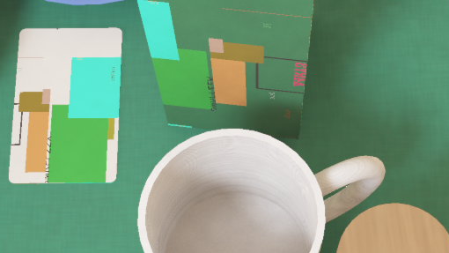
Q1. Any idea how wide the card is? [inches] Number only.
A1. 2.1

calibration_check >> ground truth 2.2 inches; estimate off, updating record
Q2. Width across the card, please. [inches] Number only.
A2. 2.2

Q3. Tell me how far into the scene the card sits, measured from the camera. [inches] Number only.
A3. 19.2

